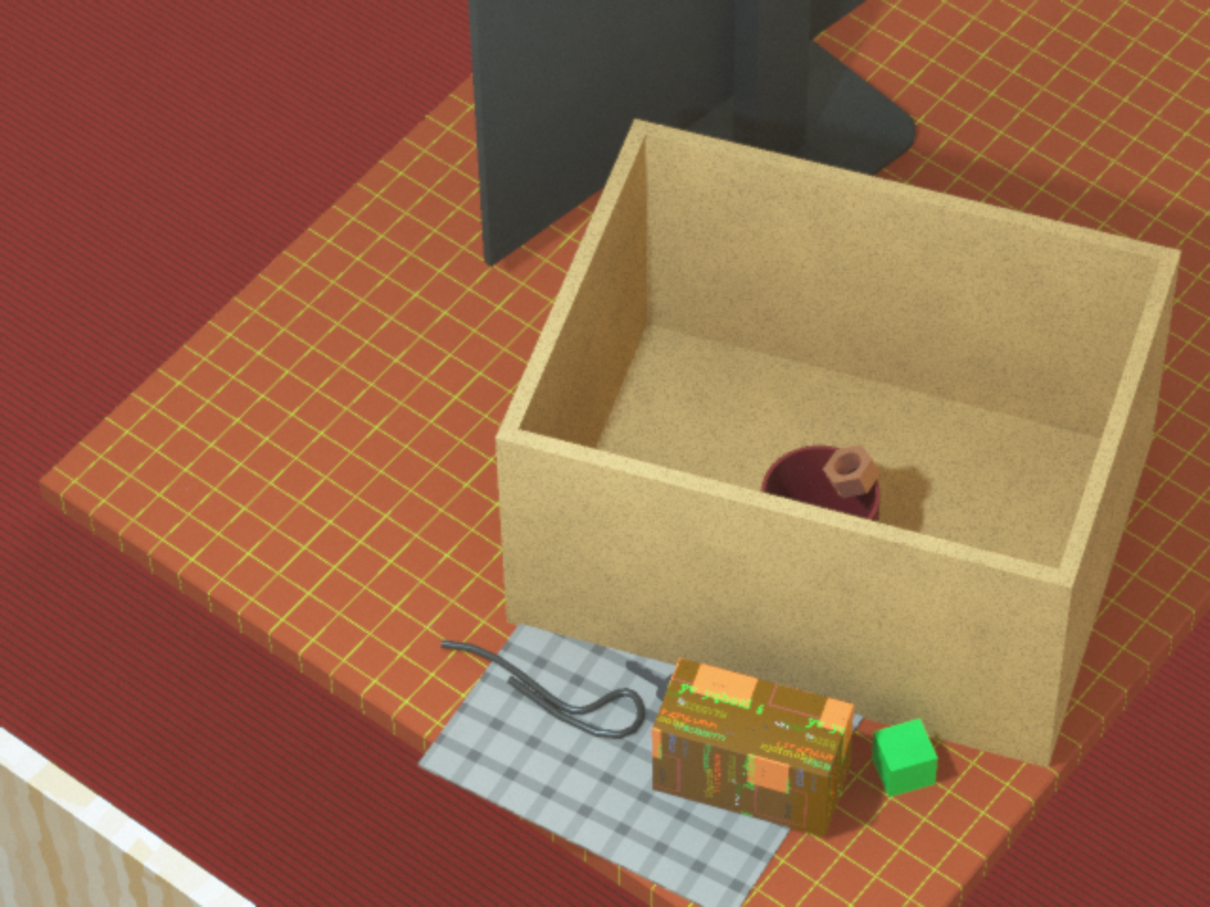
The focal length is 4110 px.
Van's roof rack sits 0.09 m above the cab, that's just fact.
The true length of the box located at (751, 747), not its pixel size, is 0.14 m.
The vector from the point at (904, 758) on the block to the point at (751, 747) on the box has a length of 0.12 m.
